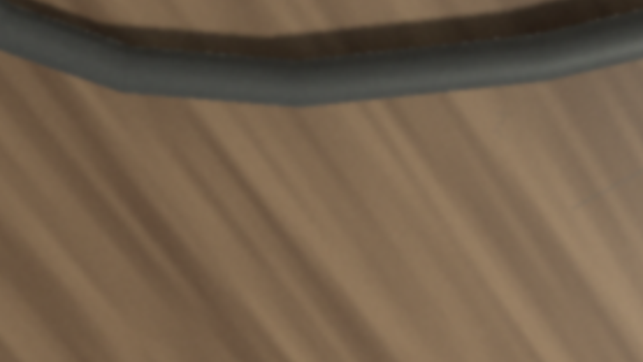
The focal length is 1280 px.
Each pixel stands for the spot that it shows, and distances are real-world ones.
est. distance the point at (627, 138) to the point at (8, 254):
8.1 cm.
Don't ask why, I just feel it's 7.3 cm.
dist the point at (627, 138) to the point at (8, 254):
8.1 cm.
